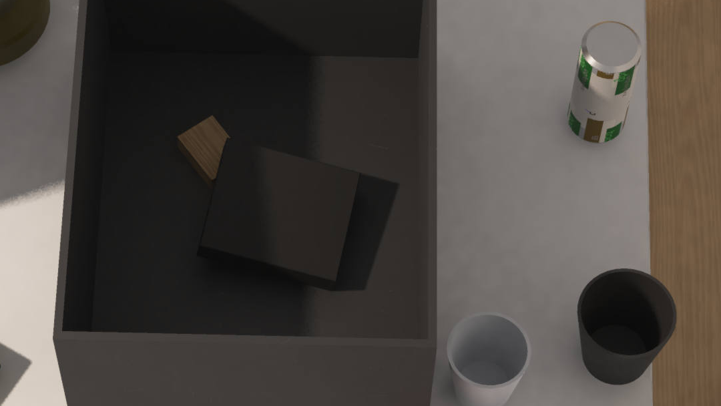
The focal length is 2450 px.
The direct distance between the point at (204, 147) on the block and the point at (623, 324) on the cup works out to 41 cm.
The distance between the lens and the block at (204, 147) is 222 cm.
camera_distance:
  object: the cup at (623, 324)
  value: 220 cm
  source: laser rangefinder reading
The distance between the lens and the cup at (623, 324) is 220 cm.
